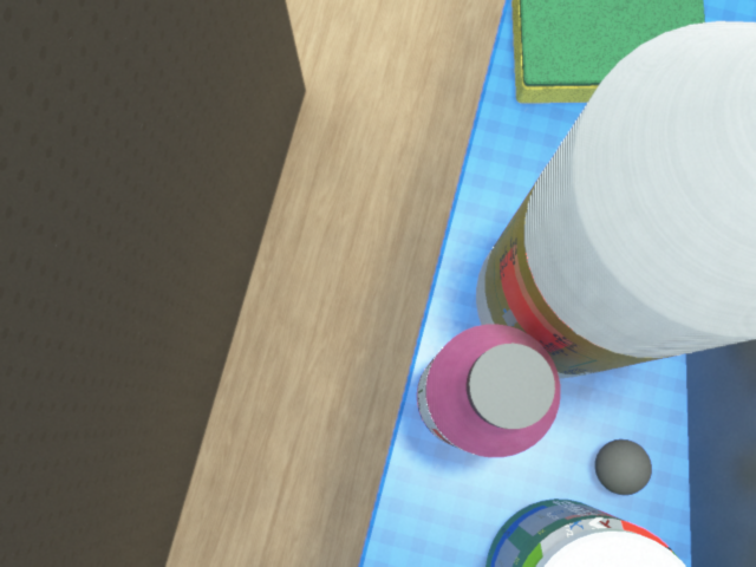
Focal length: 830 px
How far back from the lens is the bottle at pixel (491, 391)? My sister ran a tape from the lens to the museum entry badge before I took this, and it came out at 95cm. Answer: about 29.3cm
